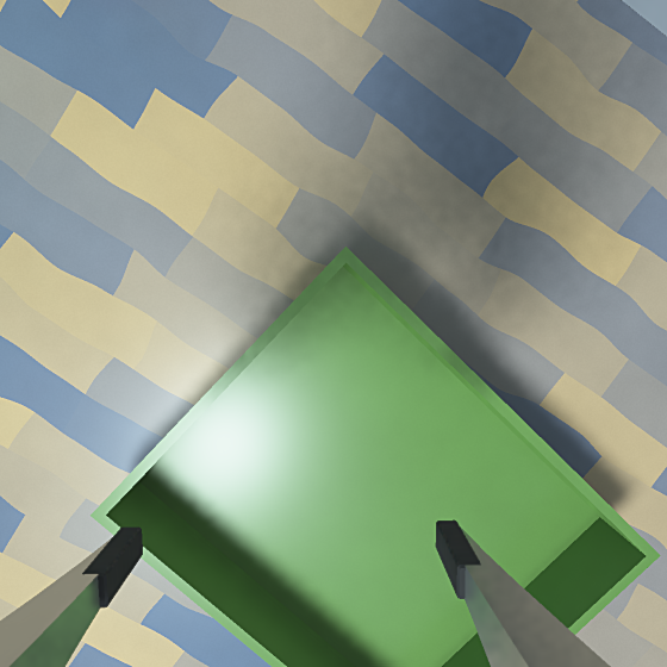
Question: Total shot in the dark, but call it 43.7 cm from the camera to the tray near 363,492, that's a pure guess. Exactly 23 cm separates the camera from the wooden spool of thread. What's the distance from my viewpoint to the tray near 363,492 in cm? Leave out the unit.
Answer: 22.4

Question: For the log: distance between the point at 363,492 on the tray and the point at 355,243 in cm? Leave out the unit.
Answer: 12.4

